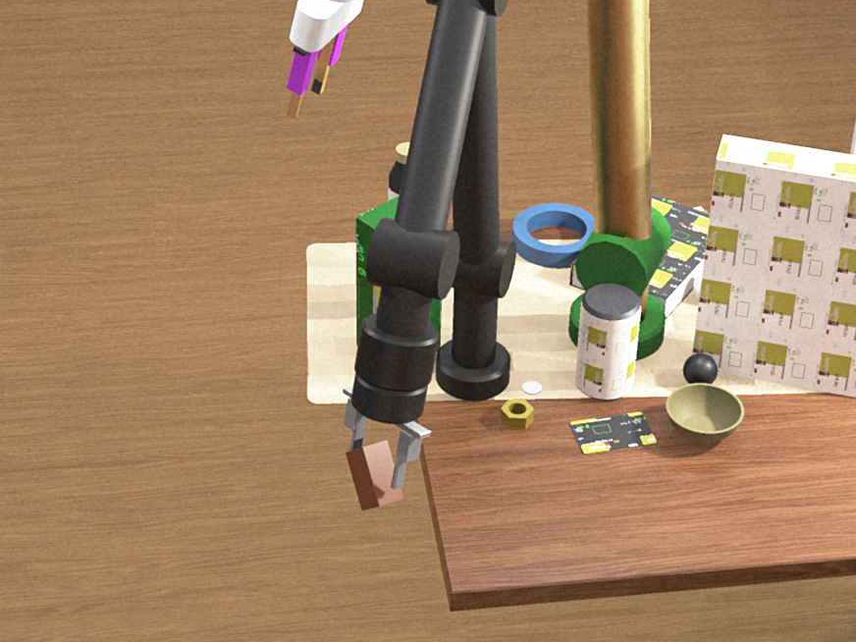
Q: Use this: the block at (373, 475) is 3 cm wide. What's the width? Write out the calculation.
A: Actual span = 3.0 cm, as given
So the width is 3.0 cm.
